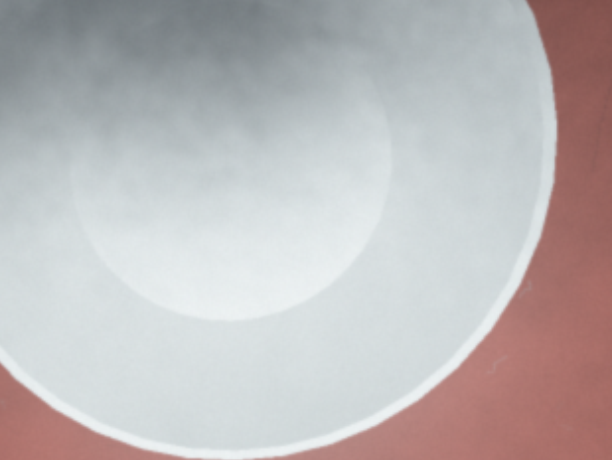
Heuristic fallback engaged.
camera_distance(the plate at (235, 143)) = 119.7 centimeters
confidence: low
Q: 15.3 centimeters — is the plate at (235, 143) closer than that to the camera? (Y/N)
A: N.
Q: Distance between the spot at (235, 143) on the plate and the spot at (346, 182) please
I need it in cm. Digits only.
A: 3.1
